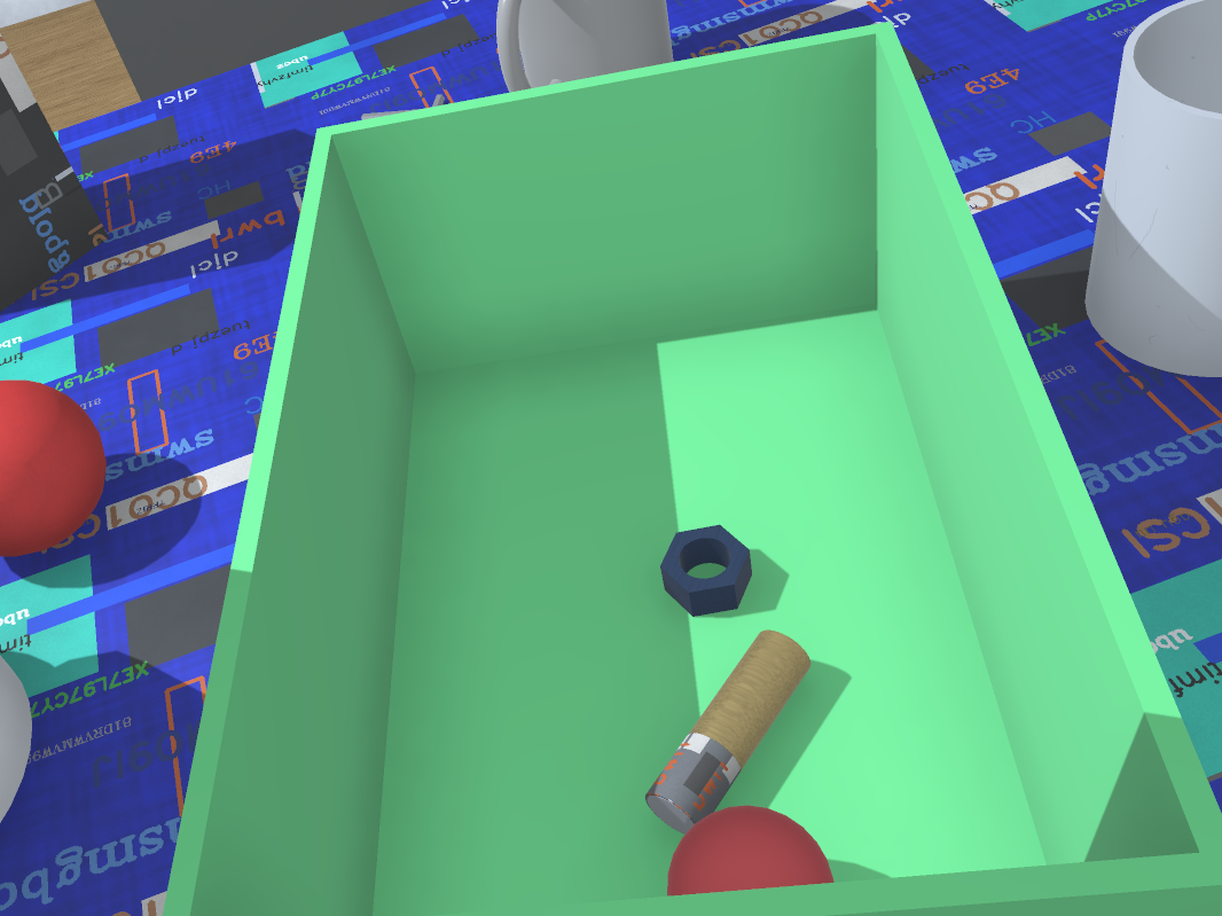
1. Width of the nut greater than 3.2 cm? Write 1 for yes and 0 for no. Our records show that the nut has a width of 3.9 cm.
1
